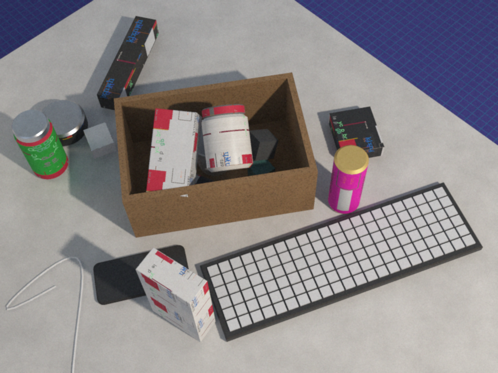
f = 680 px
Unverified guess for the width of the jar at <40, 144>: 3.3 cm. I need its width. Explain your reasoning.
Depth ≈ 111.6 cm
Endpoints: (23, 152), (56, 135)
Apparent size = sqrt((56 - 23)^2 + (152 - 135)^2) = 37 px
True size = depth * apparent size / focal length = 111.6 * 37 / 680 = 6.1 cm
